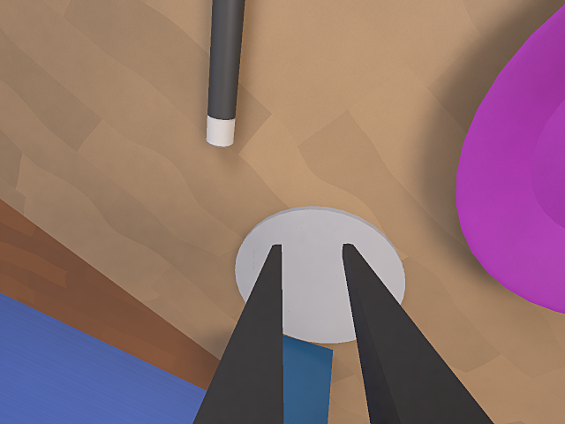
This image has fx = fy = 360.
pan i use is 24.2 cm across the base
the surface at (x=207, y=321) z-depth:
25.6 cm
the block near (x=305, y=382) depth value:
22.2 cm
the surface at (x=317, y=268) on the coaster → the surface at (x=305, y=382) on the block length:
7.3 cm
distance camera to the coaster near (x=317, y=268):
21 cm
